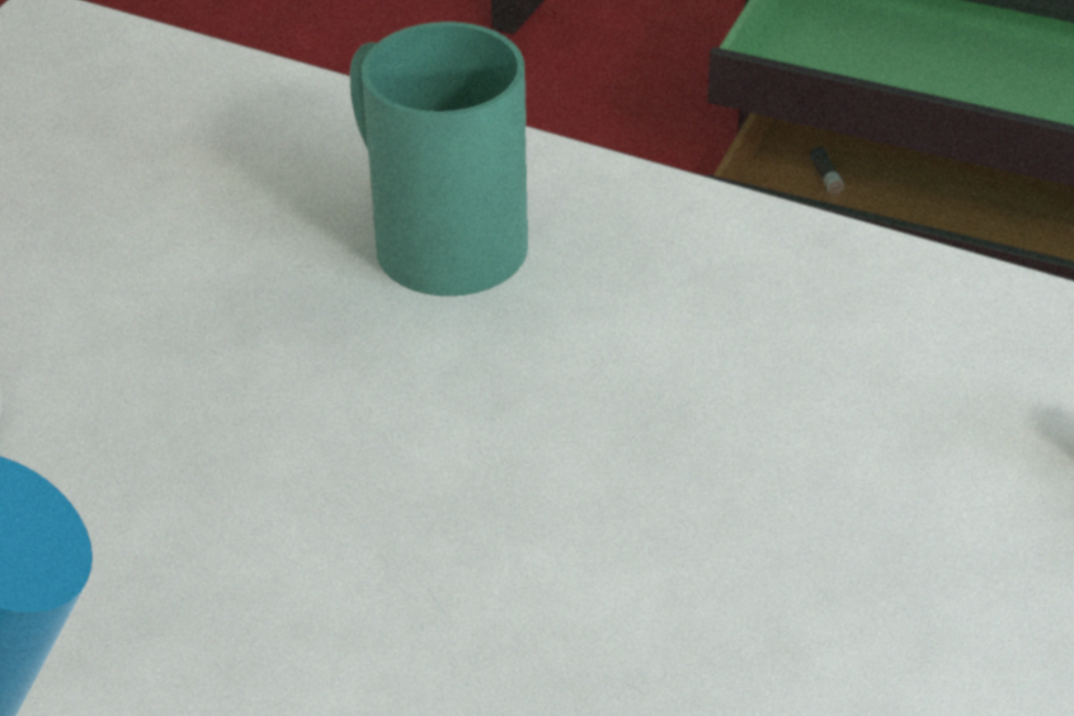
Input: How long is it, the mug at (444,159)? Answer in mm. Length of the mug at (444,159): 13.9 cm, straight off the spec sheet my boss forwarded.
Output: 139 mm
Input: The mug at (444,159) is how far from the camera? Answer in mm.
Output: 1119 mm
